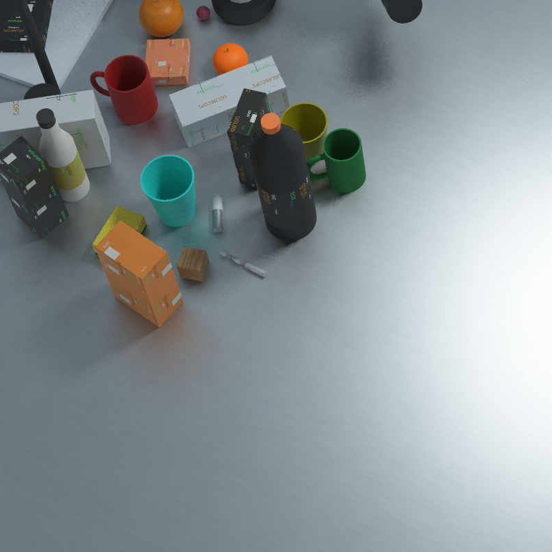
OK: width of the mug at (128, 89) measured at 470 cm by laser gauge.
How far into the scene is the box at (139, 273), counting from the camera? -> 324 cm
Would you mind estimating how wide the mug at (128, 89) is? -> It looks closer to 8 cm, so I'd double-check that 470 cm.
